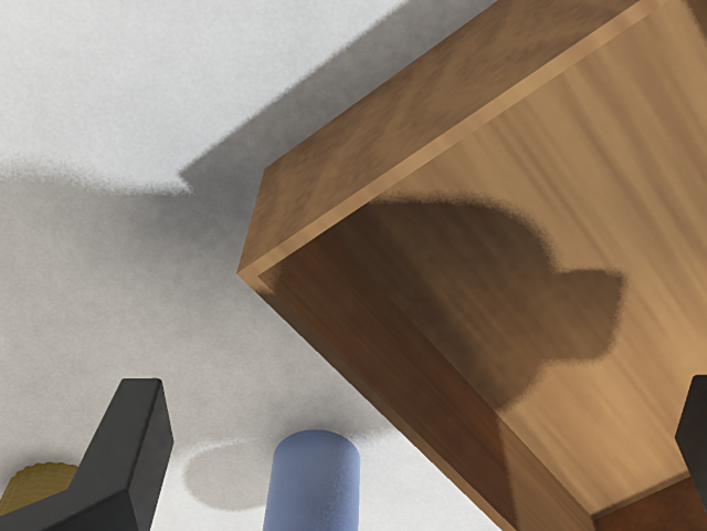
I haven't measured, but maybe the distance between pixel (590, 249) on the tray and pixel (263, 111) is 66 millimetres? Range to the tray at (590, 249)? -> 159 millimetres
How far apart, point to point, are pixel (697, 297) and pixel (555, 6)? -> 77 millimetres
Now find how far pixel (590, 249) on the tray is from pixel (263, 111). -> 69 millimetres
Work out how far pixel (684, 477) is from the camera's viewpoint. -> 194 millimetres
